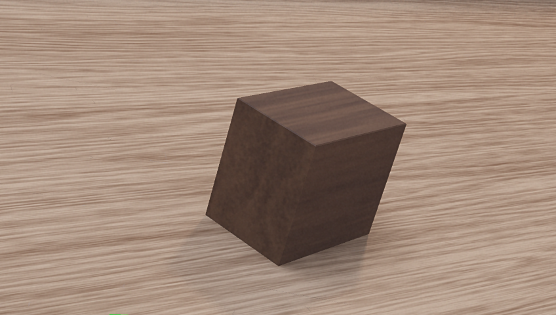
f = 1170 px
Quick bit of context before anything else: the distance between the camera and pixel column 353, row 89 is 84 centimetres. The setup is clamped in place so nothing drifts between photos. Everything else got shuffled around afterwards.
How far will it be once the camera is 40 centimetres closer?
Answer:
44 centimetres.
